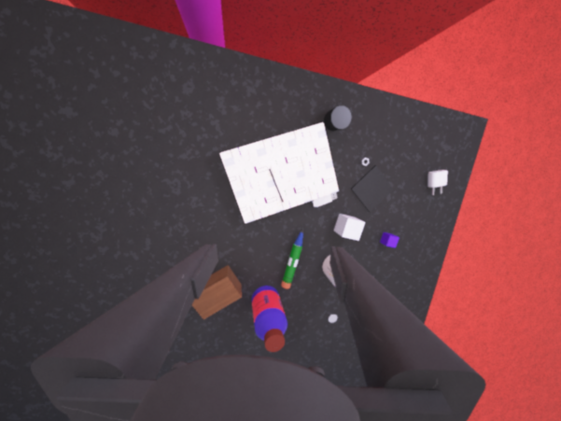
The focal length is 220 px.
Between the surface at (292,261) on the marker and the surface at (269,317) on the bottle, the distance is 104 mm.
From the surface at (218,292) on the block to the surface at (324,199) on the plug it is 244 mm.
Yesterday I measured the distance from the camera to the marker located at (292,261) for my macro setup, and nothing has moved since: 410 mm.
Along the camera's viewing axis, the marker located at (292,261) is 410 mm out.
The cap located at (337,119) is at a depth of 351 mm.
